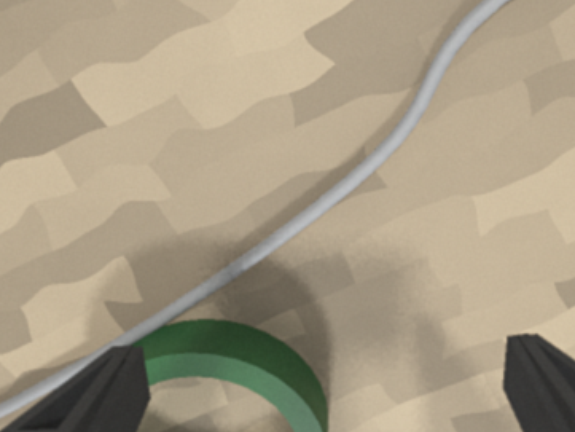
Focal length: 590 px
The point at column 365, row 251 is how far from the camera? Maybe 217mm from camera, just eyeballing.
221mm
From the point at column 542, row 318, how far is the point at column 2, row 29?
221mm
